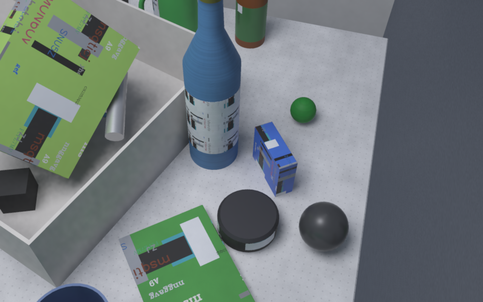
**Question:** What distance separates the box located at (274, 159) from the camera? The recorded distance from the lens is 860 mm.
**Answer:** That's 860 mm.

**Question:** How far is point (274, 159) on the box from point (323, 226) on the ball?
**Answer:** It comes to 146 mm.

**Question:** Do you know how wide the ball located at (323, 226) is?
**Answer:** 80 mm wide.

